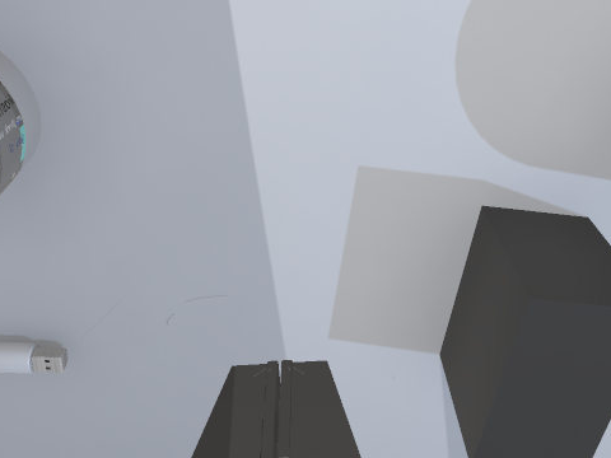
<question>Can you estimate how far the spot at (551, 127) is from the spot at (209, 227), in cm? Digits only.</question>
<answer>13.3</answer>
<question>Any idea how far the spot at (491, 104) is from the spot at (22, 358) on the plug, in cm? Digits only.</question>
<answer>20.8</answer>
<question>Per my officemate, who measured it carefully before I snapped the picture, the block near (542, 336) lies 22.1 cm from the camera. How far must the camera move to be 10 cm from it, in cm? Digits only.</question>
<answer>12.1</answer>
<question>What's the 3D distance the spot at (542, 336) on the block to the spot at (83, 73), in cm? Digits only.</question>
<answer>18.7</answer>
